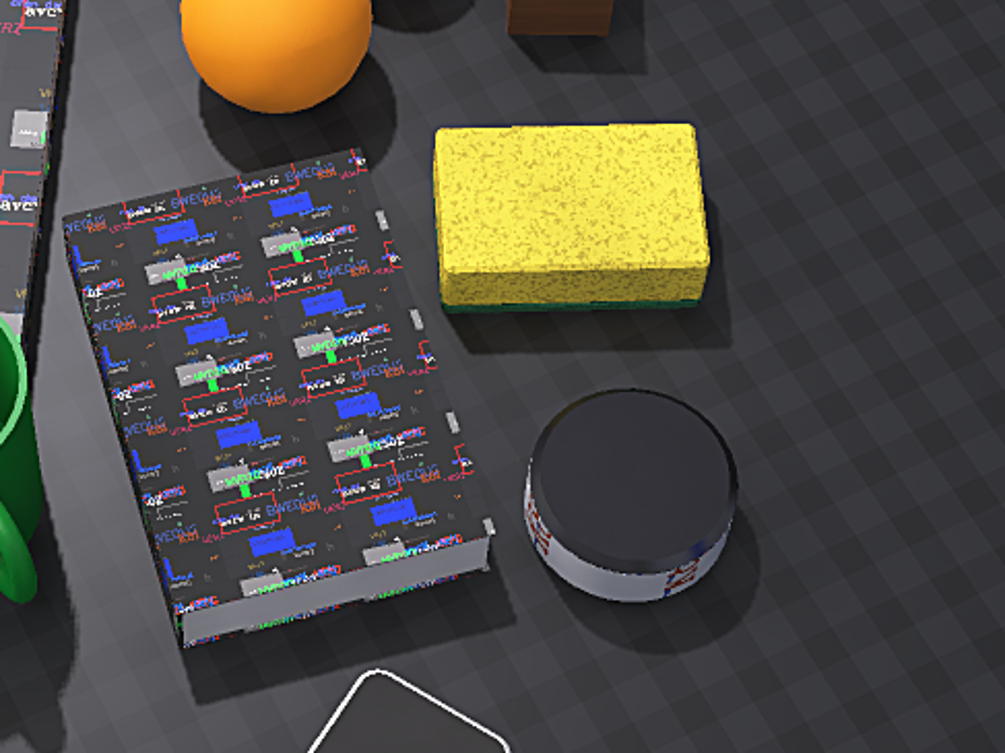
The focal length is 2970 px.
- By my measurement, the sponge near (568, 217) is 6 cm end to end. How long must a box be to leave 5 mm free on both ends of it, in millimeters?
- 70 mm
